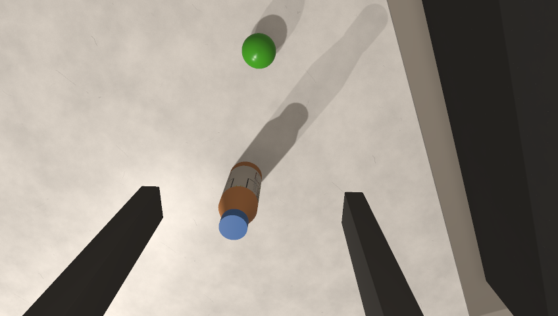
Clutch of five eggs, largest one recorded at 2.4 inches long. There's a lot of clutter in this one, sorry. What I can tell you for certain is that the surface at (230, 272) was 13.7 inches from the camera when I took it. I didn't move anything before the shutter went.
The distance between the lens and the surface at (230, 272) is 13.7 inches.
